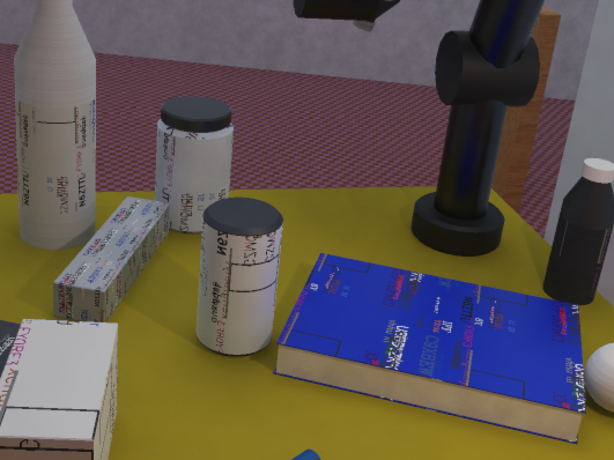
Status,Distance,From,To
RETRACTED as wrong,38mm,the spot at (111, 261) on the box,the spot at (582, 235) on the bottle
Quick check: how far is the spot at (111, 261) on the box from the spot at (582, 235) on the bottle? Around 445mm, point to point.
